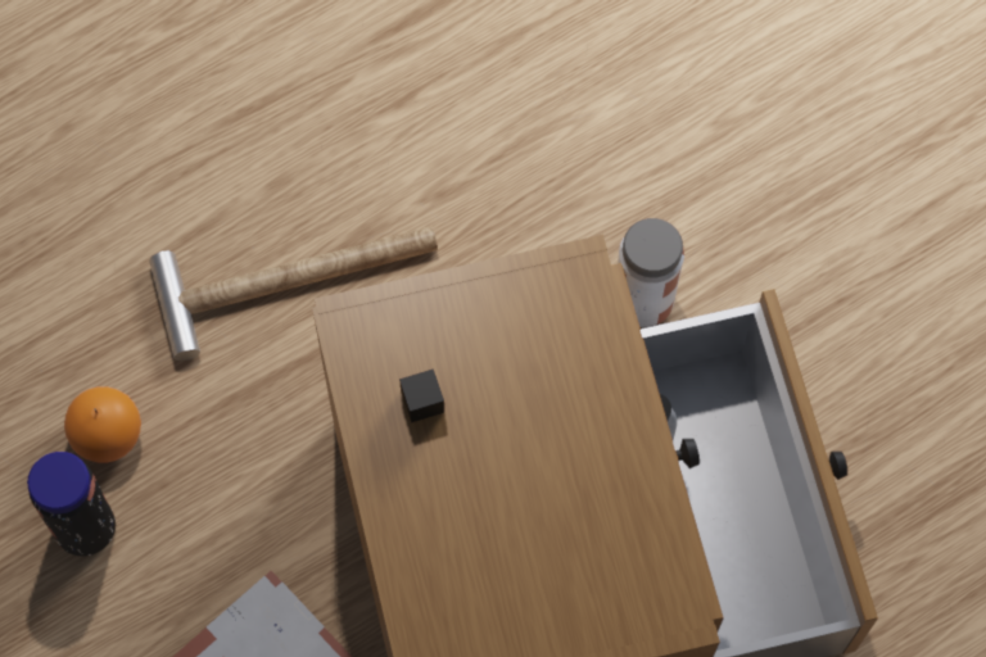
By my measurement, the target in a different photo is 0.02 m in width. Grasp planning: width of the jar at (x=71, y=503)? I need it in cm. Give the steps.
Depth ≈ 196.9 cm
Endpoints: (43, 520), (99, 488)
Size in the image = √((99 - 43)² + (520 - 488)²) = 64 px
Focal length ≈ 2160 px
True size = depth × size in the image / focal length = 196.9 × 64 / 2160 = 5.8 cm
